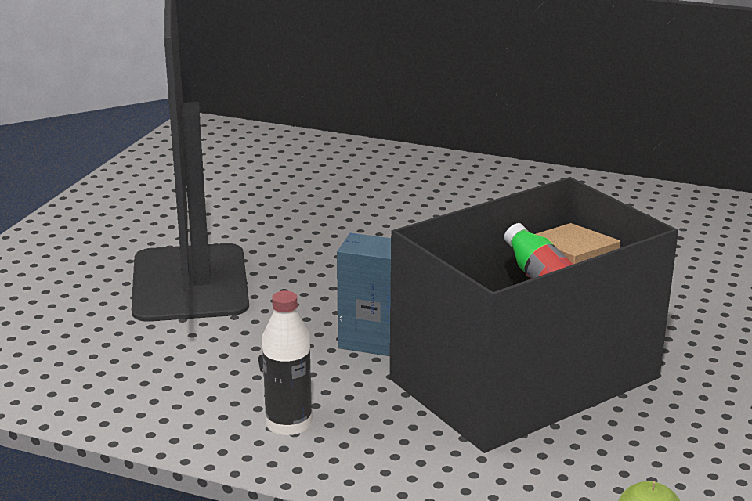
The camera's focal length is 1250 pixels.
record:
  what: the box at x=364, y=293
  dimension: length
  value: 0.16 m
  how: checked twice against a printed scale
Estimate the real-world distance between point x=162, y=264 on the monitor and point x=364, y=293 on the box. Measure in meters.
0.4

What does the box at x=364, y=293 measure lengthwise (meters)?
0.16

